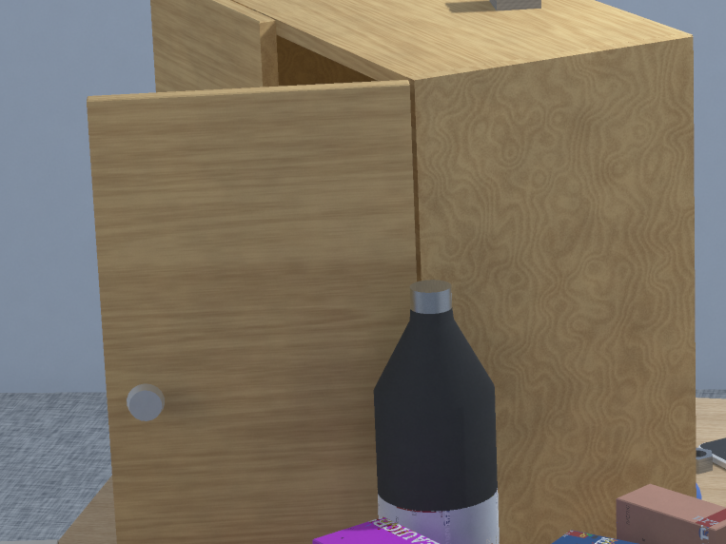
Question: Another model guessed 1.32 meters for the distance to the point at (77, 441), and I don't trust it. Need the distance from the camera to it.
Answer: Approx. 5.15 meters

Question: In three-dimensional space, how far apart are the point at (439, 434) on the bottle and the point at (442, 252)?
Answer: Approx. 0.15 meters

